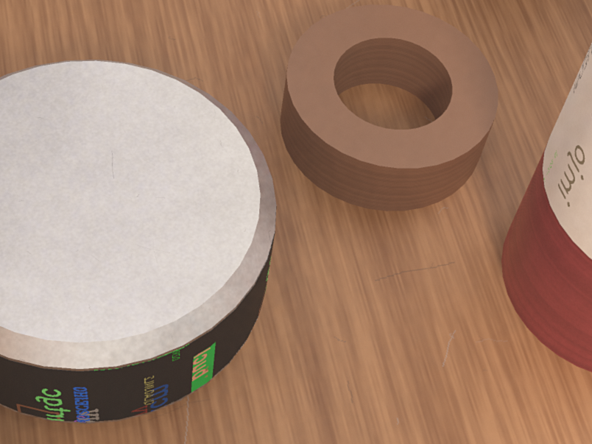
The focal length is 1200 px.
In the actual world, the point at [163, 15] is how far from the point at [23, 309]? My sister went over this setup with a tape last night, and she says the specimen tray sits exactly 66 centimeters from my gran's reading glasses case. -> Around 12.7 centimeters
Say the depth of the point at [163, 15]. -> Around 34.8 centimeters
